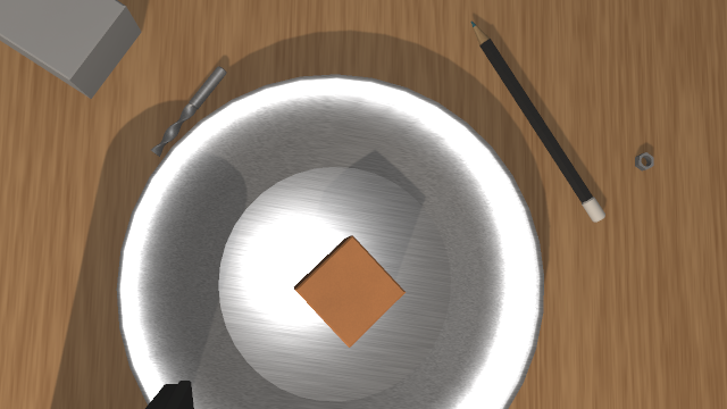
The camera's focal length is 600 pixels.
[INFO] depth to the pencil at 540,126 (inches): 14
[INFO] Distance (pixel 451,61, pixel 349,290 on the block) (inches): 6
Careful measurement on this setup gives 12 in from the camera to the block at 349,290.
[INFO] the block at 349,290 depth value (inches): 12
